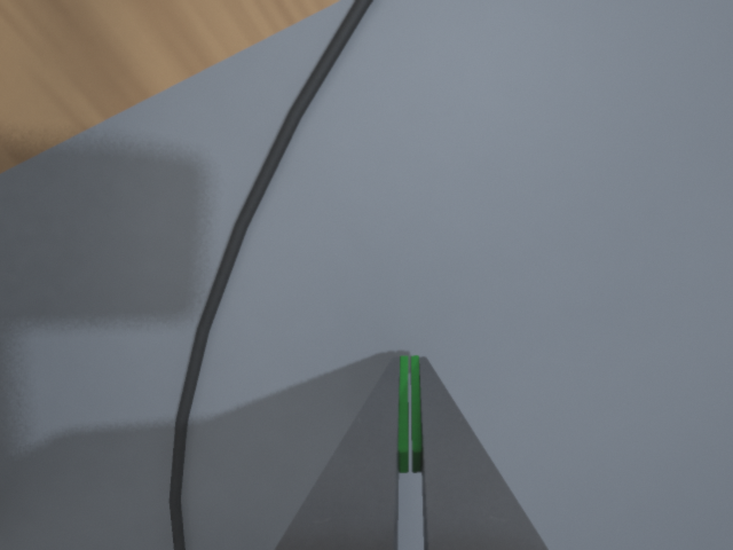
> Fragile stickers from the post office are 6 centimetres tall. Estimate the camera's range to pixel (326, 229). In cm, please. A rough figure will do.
12 centimetres
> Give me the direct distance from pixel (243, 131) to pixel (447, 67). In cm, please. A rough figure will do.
5 centimetres
